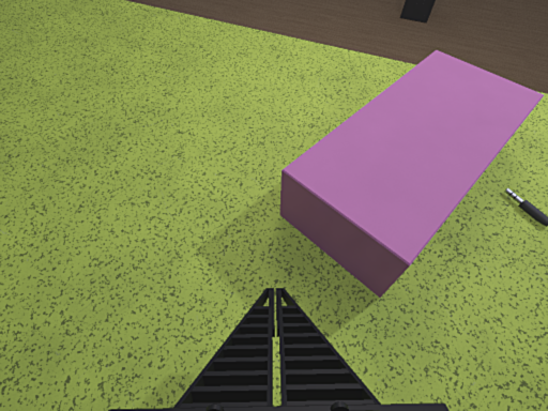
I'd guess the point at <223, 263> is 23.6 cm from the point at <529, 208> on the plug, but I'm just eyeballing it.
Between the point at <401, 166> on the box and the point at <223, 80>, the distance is 21.6 cm.
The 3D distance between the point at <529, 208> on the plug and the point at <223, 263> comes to 22.5 cm.
